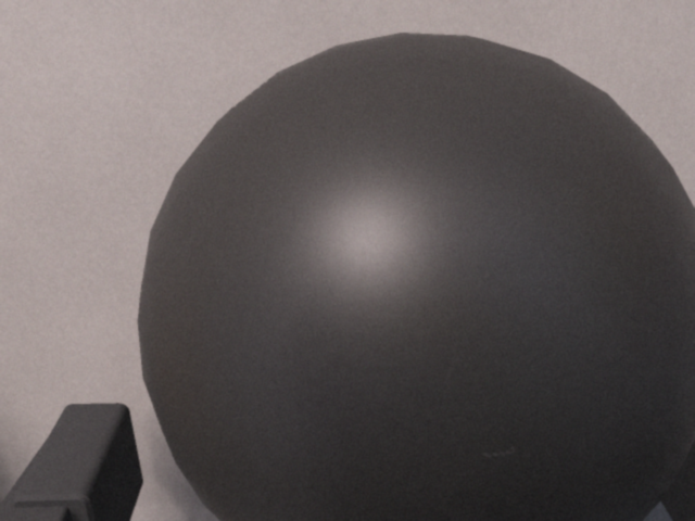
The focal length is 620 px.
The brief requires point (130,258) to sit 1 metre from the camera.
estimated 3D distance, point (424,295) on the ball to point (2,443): 0.098 metres
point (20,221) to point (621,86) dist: 0.089 metres
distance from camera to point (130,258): 0.095 metres
